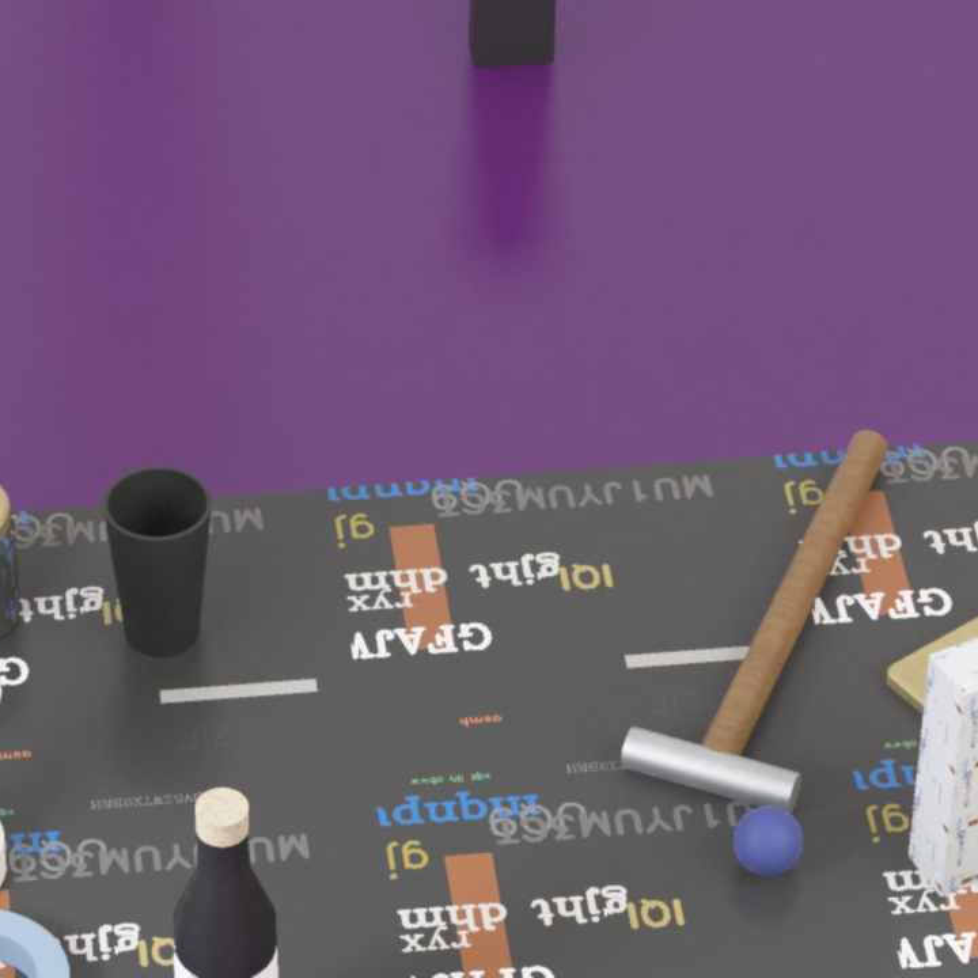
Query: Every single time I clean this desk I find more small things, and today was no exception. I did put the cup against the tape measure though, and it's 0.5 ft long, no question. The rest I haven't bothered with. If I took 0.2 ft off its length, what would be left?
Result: That would be 0.3 ft.
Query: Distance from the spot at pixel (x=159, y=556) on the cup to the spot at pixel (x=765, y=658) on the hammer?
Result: 1.6 ft
